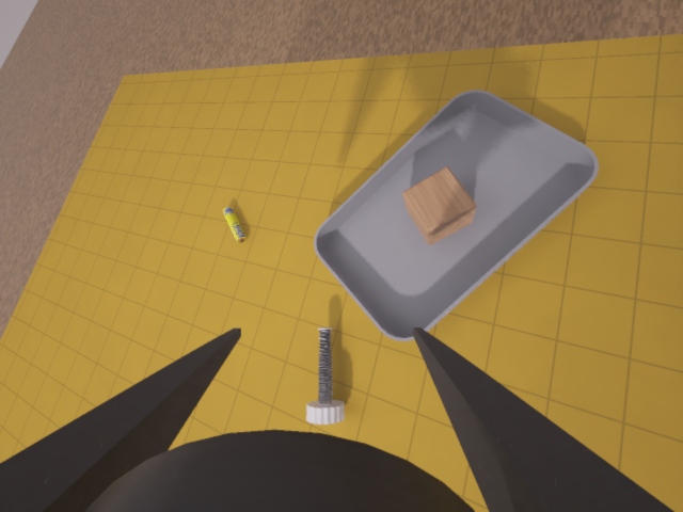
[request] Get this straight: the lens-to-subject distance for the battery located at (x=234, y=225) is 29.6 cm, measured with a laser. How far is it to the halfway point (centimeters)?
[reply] 14.8 cm
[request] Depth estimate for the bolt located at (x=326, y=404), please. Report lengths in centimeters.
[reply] 21.2 cm
